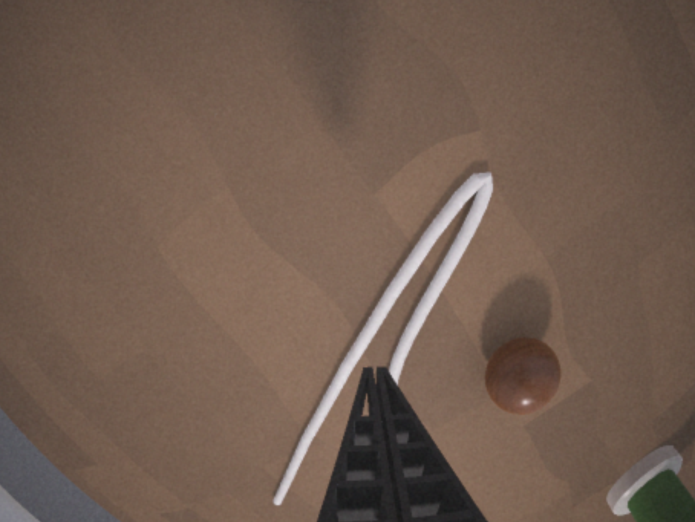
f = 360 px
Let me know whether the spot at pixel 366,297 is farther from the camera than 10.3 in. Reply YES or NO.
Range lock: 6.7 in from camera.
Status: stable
NO.
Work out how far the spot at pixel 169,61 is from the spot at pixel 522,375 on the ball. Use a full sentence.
The vector from the spot at pixel 522,375 on the ball to the spot at pixel 169,61 has a length of 8.4 in.
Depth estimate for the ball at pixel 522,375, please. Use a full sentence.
The distance from the camera to the ball at pixel 522,375 is 5.8 in.
